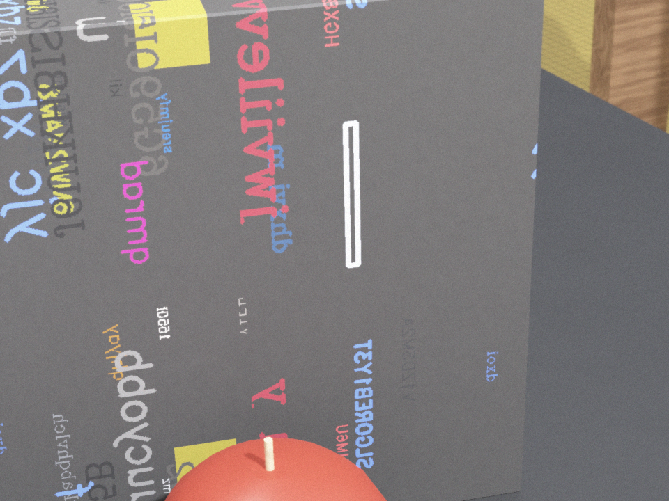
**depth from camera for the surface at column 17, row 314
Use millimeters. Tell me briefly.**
Depth: 429 millimetres.

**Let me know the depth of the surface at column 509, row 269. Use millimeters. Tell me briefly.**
It's roughly 462 millimetres from the lens.

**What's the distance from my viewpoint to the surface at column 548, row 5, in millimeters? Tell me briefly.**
Depth: 3964 millimetres.

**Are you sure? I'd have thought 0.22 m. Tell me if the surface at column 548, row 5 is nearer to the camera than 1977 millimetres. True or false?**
false

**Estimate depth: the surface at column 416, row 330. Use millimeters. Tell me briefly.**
I'd estimate 465 millimetres.

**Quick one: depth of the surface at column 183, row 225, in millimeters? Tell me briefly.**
I'd say 428 millimetres.

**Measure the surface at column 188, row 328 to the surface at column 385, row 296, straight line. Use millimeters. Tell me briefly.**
The distance is about 64 millimetres.

